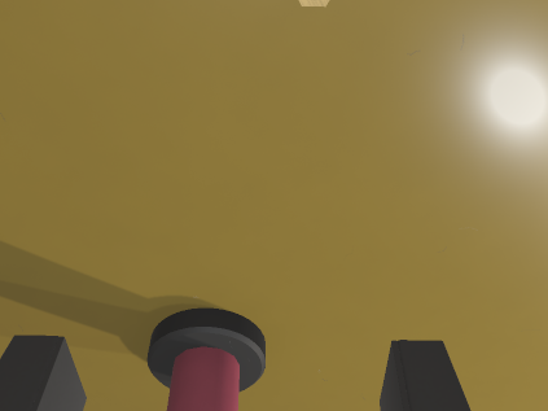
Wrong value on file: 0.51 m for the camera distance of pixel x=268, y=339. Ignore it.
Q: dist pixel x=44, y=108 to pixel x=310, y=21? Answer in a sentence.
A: The distance is about 0.152 m.
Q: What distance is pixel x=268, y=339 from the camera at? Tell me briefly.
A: About 0.447 m.
